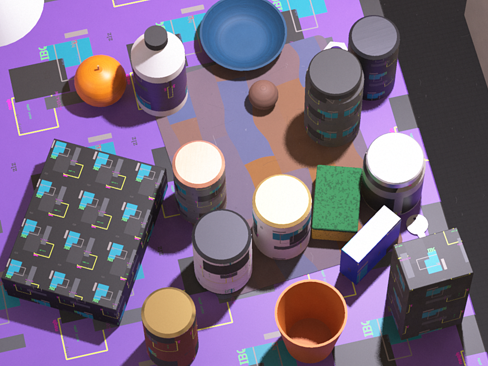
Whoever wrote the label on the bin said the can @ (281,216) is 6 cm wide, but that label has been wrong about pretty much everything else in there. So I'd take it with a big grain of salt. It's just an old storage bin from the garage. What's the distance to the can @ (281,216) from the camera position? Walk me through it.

Physical span ≈ 7.2 cm
Opposite edges: (252, 217), (310, 217)
Span in pixels = 310 - 252 = 58 px
Focal length ≈ 2030 px
Depth = focal length · physical span / span in pixels = 2030 · 7.2 / 58 = 252.0 cm
